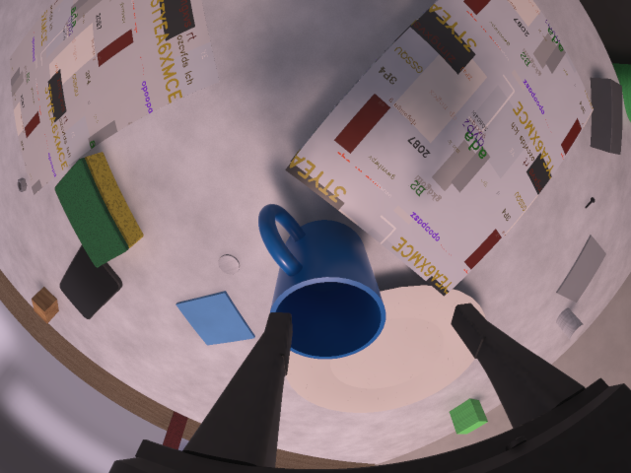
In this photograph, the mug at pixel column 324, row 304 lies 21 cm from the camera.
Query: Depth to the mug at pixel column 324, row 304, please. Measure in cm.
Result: 21 cm
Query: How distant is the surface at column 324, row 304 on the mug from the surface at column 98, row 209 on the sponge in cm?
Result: 21 cm
